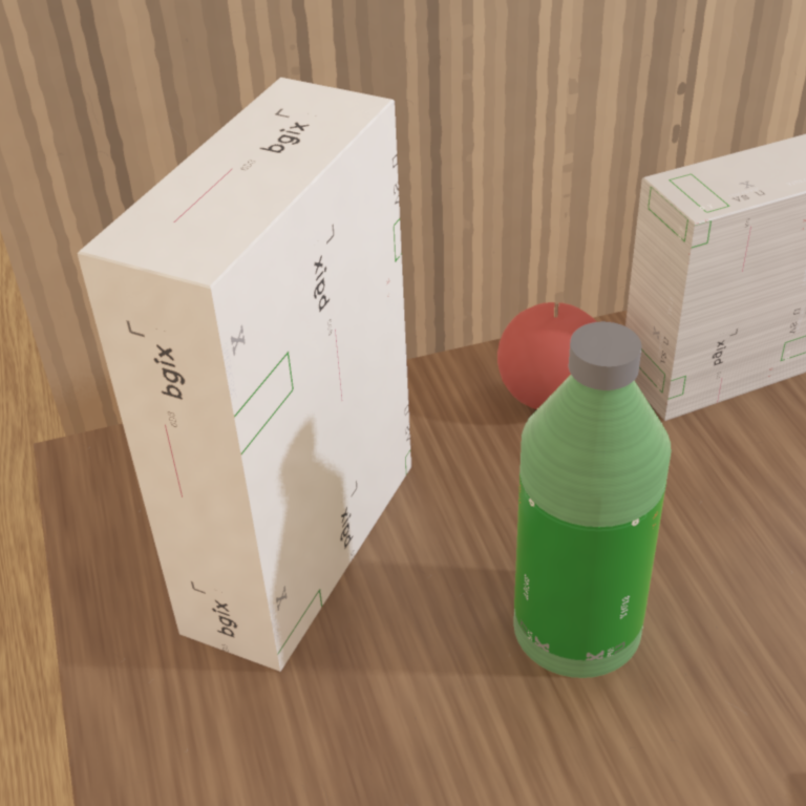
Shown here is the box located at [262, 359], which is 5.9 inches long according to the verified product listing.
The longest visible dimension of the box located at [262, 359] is 5.9 inches.
